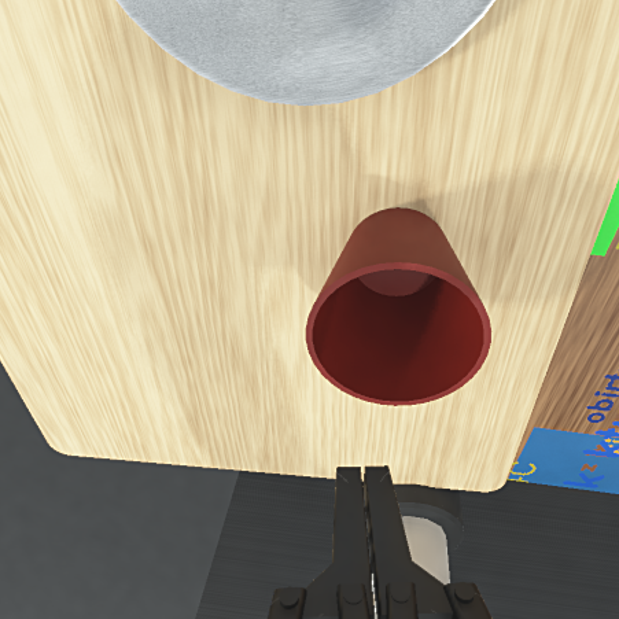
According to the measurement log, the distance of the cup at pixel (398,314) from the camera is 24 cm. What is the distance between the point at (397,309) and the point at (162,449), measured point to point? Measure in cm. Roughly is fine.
22 cm
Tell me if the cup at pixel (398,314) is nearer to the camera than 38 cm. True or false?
true
